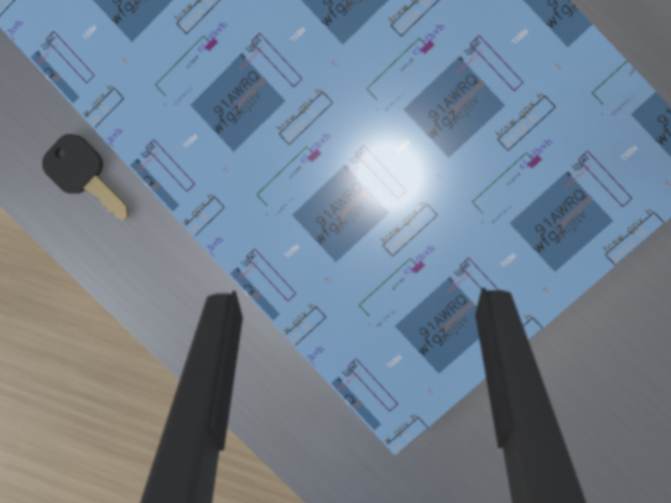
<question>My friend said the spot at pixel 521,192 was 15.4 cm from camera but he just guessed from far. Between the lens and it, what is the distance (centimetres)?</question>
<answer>19.6 cm.</answer>
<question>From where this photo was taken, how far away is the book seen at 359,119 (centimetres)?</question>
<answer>20 cm.</answer>
